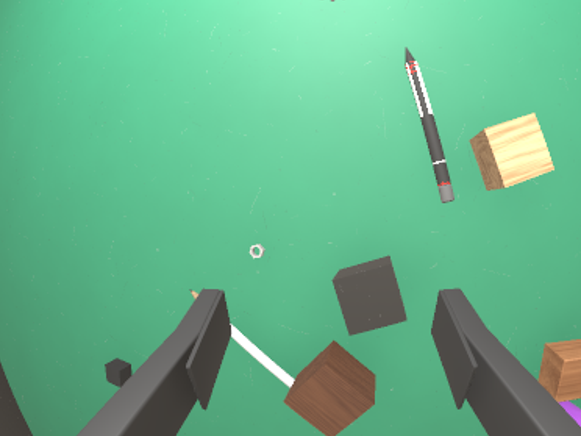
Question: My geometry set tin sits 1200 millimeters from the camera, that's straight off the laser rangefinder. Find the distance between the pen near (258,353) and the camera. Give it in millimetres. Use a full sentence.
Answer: The pen near (258,353) has a depth from the camera of 261 millimeters.

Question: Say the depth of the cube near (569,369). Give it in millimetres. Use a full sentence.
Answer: The distance from the camera to the cube near (569,369) is 172 millimeters.

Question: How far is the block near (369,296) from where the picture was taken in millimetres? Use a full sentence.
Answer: The distance between the lens and the block near (369,296) is 207 millimeters.

